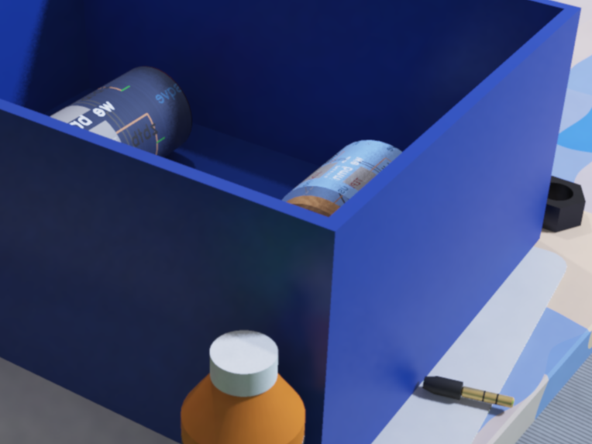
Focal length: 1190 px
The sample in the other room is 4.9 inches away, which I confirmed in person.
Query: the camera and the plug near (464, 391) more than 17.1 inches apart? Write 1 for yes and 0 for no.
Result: 1
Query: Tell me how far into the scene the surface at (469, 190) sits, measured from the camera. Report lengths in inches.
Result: About 25.6 inches from the camera.
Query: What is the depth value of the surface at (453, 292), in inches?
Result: The depth is 27 inches.
